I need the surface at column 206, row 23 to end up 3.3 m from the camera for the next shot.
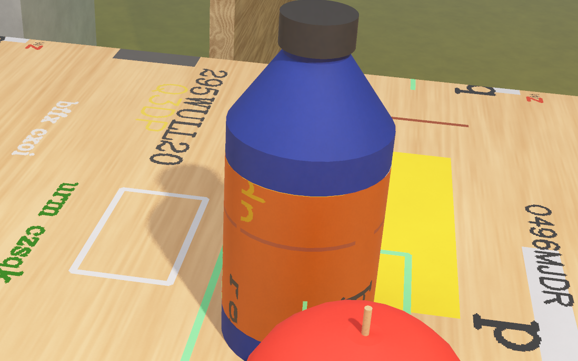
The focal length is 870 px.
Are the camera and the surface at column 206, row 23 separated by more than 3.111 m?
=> No
